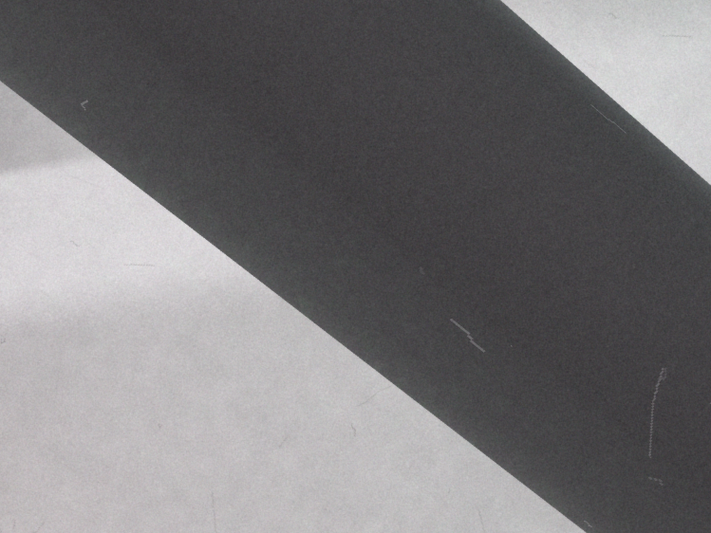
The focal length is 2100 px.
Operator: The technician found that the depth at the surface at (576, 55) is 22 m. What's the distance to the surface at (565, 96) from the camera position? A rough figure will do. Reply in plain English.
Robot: Looks like 11 inches.
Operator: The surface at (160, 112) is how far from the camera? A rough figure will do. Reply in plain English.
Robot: Estimated at 10 inches.
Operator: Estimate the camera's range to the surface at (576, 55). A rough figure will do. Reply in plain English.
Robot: About 22 inches, going by the photo. Is 22 m a typo?
